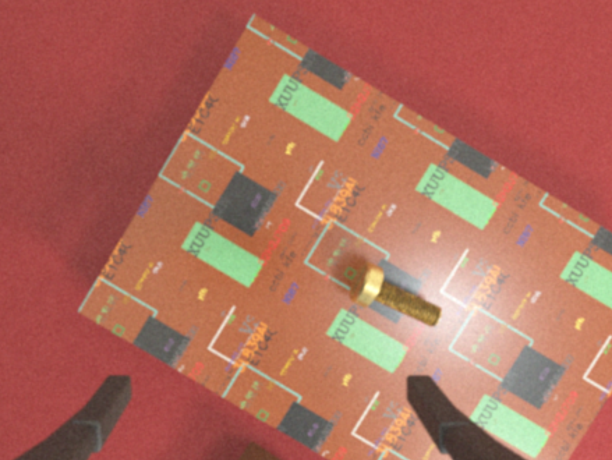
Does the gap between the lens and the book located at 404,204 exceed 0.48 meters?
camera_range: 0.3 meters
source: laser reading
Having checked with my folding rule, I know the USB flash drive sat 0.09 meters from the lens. No
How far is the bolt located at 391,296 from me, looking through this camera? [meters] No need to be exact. 0.29 meters
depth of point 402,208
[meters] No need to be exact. 0.3 meters
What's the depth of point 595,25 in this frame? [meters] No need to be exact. 0.35 meters
